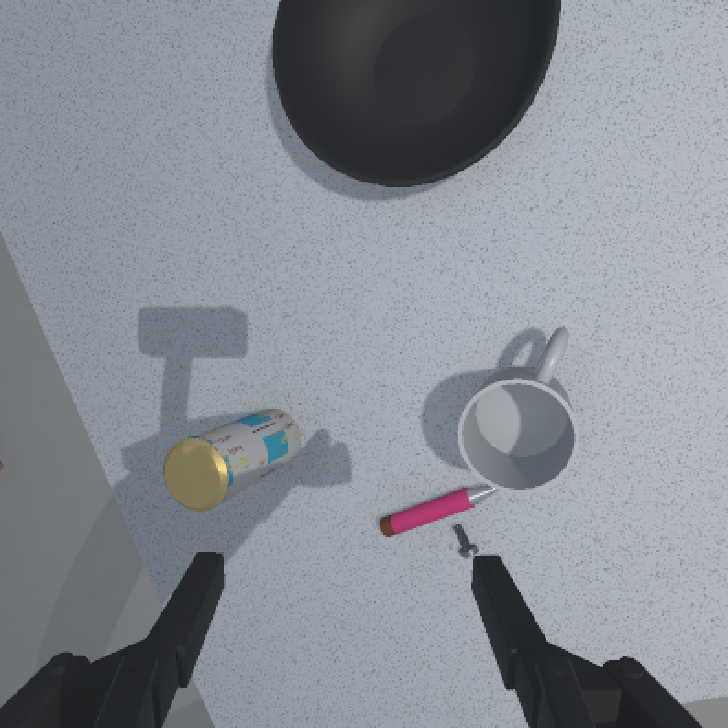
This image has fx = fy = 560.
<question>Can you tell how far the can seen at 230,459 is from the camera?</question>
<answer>approximately 390 mm</answer>
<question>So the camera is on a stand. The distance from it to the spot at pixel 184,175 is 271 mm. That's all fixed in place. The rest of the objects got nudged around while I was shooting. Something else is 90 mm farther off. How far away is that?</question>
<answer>361 mm</answer>
